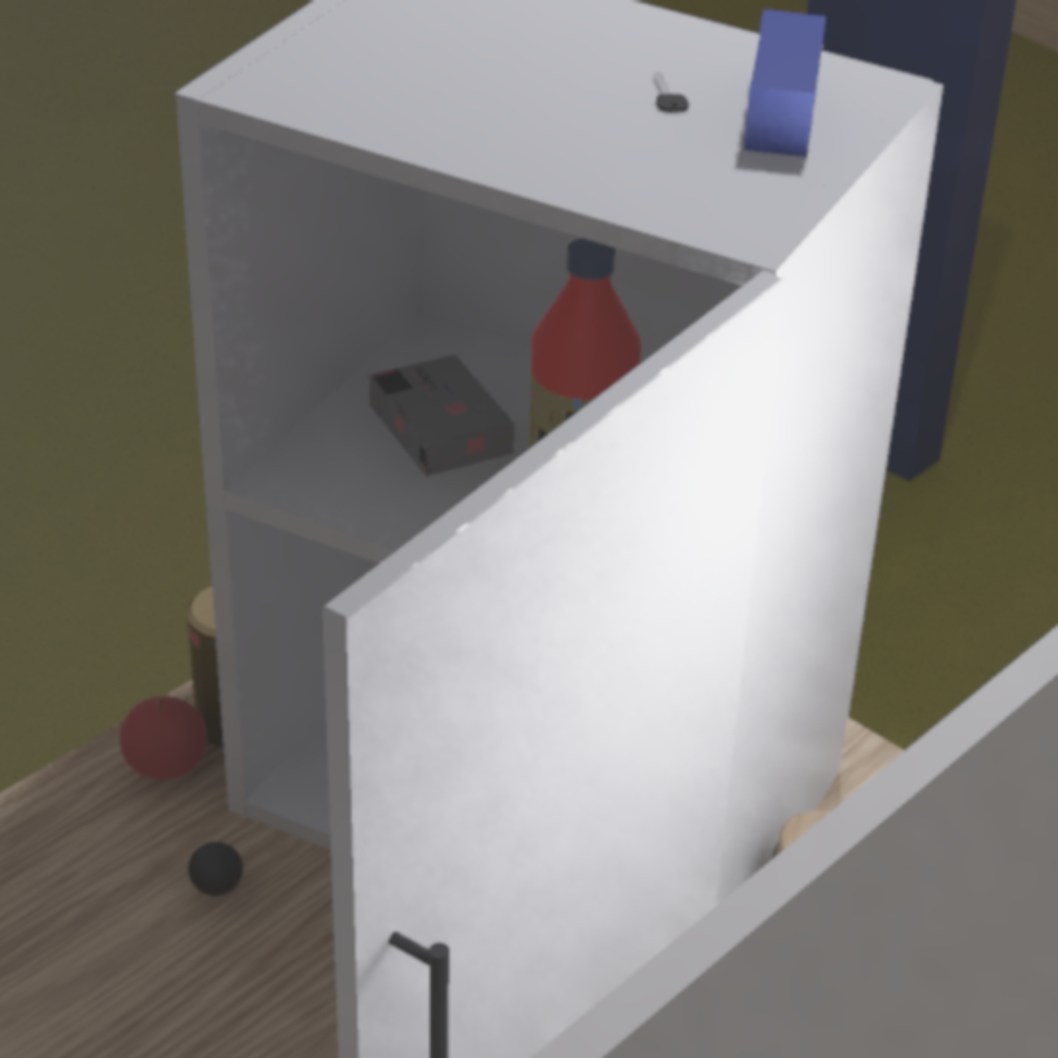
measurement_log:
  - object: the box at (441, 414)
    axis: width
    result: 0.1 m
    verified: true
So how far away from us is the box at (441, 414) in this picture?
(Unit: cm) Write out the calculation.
Real size = 10.0 cm (as stated)
Edges: (387, 427), (496, 400)
Size in pixels = sqrt((496 - 387)^2 + (427 - 400)^2) = 112 px
Focal length ≈ 2340 px
Depth = focal length * real size / size in pixels = 2340 * 10.0 / 112 = 208.9 cm
